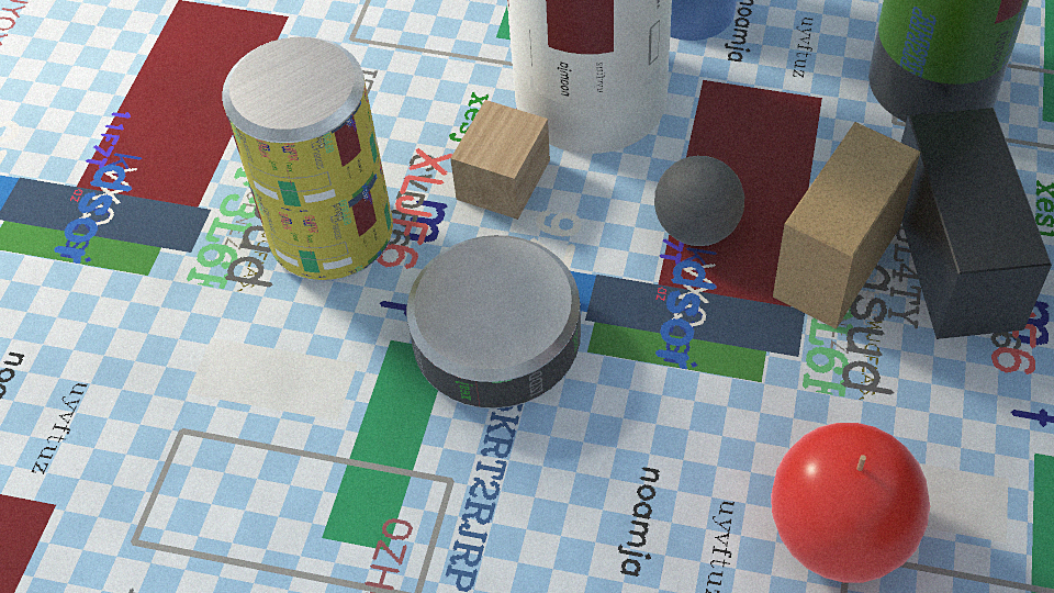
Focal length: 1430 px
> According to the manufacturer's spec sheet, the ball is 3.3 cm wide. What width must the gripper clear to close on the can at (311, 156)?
4.6 cm.
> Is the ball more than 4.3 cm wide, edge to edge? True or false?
False.
